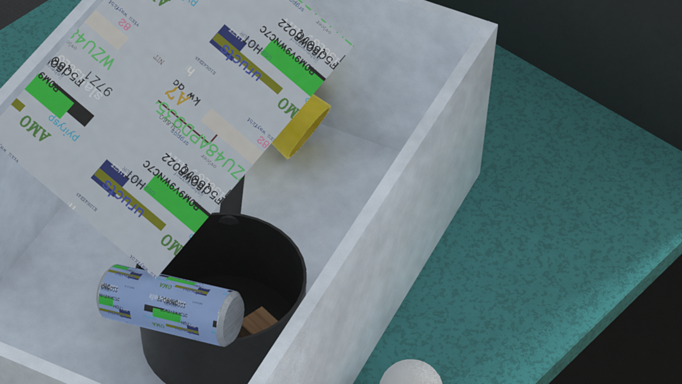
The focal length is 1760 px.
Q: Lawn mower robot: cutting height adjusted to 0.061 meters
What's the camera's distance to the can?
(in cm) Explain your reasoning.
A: True size ≈ 14.1 cm
Edges: (97, 287), (242, 322)
Size in pixels = sqrt((242 - 97)^2 + (322 - 287)^2) = 149 px
Distance from the camera = focal length * true size / size in pixels = 1760 * 14.1 / 149 = 166.6 cm
